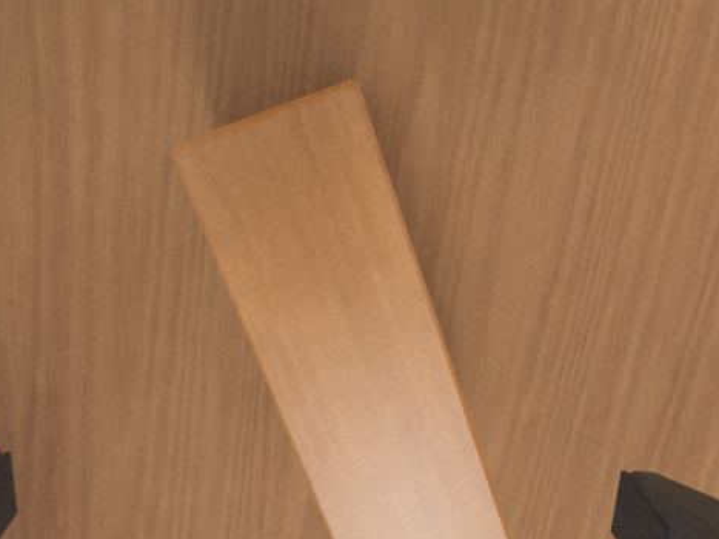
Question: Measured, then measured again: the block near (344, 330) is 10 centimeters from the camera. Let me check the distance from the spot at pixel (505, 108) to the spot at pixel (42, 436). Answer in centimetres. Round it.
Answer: 13 centimeters.

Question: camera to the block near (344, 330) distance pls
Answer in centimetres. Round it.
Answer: 10 centimeters.

